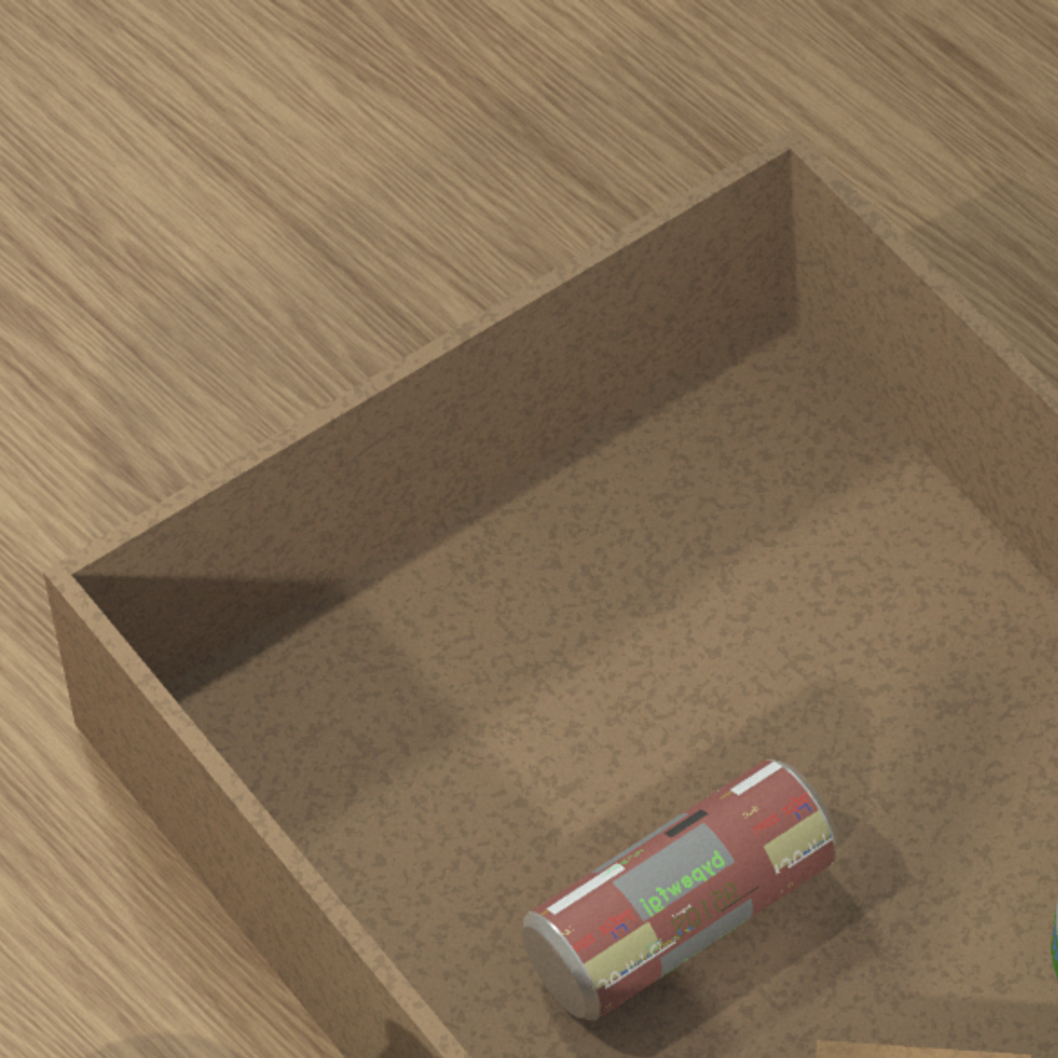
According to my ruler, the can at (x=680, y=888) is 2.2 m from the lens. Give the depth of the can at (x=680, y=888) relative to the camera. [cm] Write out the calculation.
Distance ≈ 220.0 cm, as given
Answer: 220.0 cm
